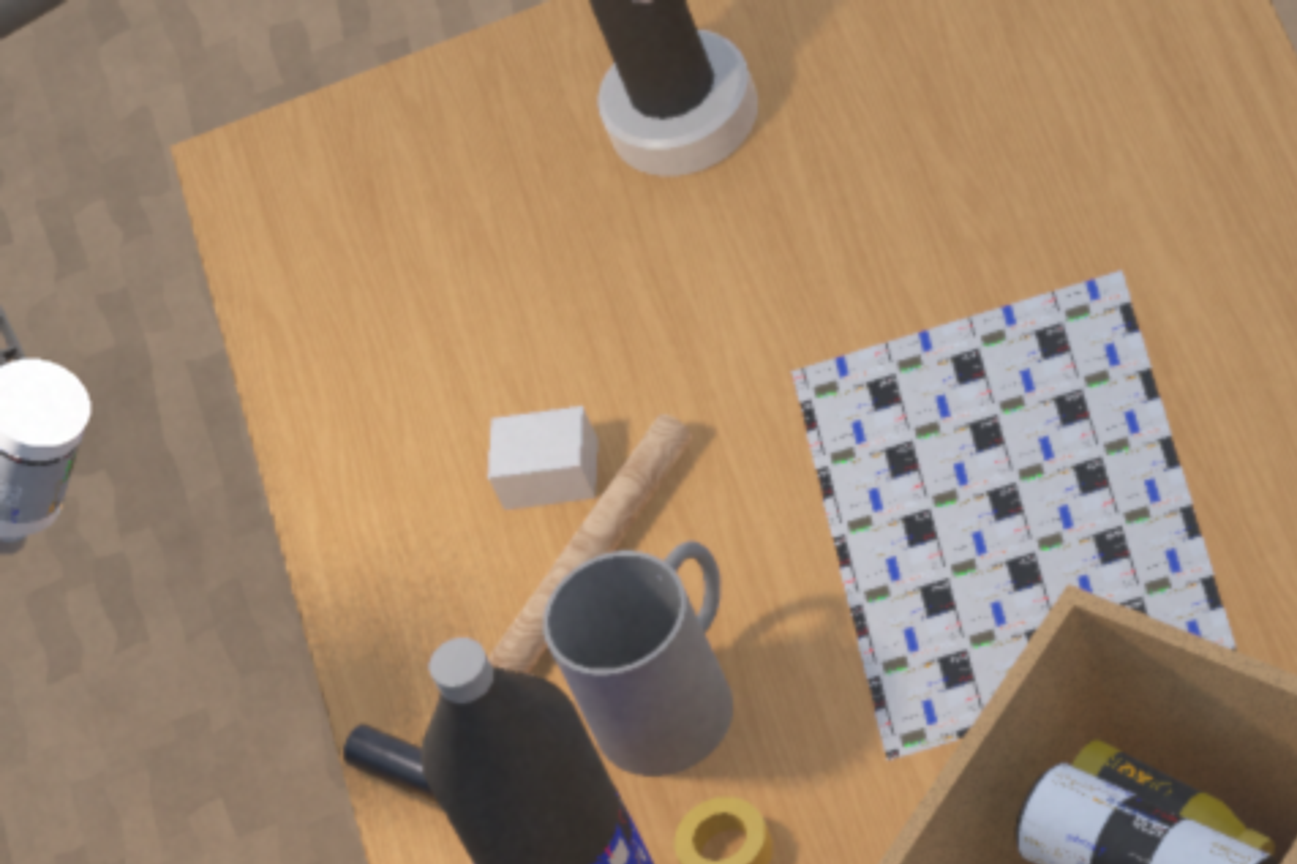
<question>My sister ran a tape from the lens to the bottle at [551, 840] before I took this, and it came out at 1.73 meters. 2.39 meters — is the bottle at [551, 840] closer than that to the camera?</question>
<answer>yes</answer>
